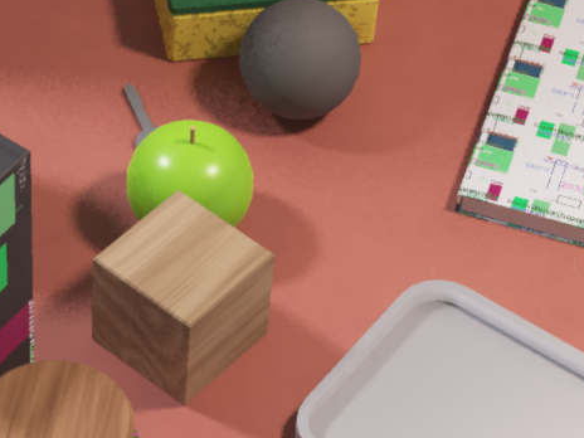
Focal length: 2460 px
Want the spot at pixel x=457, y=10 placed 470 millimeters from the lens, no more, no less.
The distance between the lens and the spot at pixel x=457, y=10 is 1339 millimeters.
